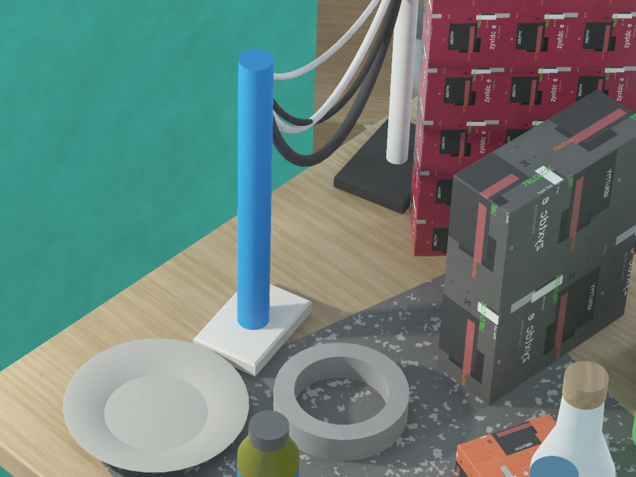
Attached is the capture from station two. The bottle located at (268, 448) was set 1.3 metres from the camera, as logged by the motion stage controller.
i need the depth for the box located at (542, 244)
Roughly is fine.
1.4 metres
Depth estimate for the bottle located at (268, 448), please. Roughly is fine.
1.3 metres
